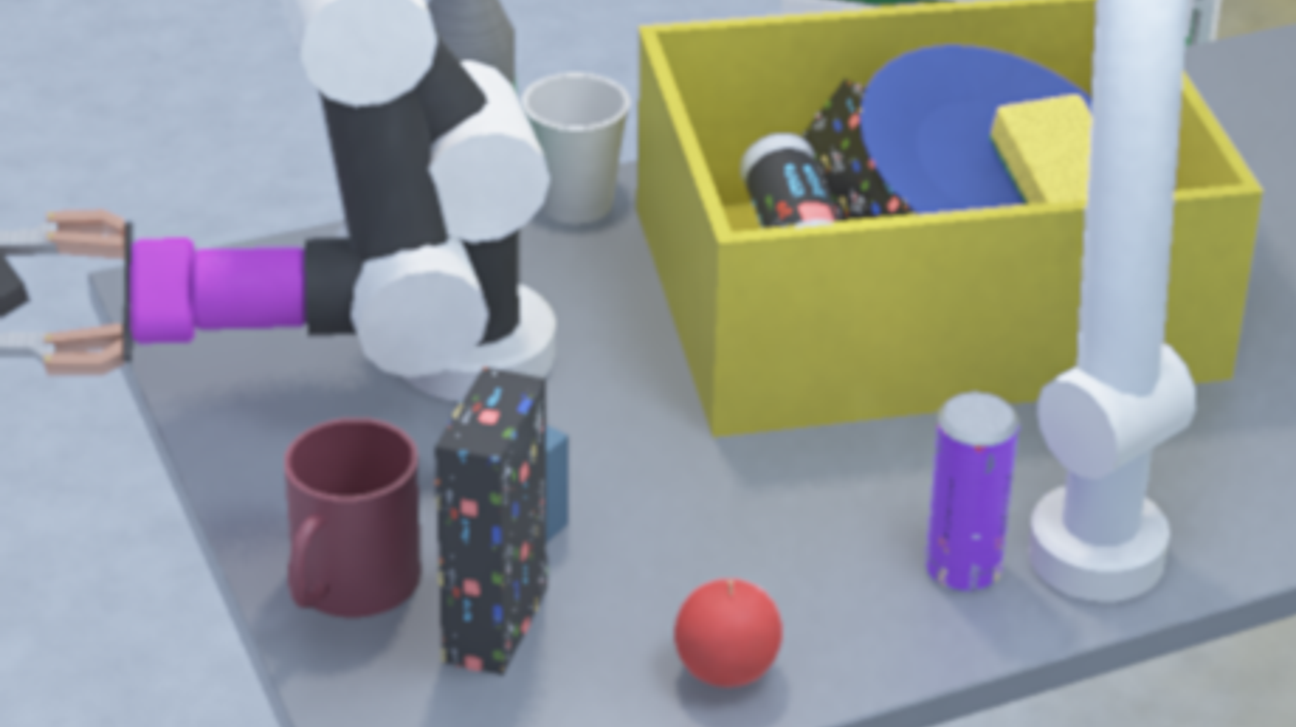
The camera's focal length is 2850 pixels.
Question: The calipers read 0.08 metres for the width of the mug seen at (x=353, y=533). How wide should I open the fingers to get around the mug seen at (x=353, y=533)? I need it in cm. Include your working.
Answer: Actual size = 8.0 cm (from the question)
No estimate is needed, so the answer is 8.0 cm.
